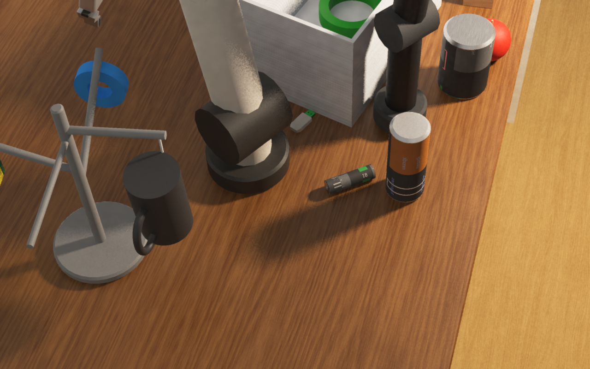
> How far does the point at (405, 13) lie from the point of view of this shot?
124 cm
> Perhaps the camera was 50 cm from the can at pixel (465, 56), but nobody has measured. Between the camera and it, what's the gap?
138 cm
